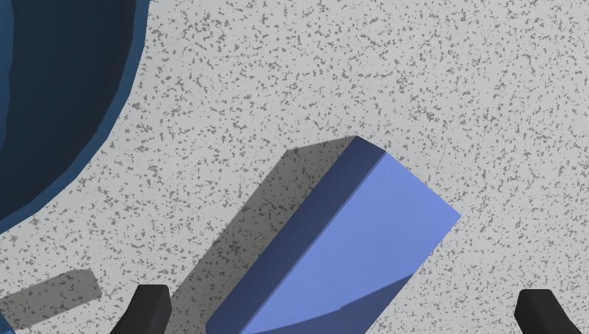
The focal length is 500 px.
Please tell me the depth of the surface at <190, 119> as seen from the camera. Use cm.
17.6 cm
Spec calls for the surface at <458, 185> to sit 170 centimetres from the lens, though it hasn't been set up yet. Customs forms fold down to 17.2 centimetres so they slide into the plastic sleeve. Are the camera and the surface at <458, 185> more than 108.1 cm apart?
no
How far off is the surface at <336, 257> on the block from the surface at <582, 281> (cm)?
14 cm
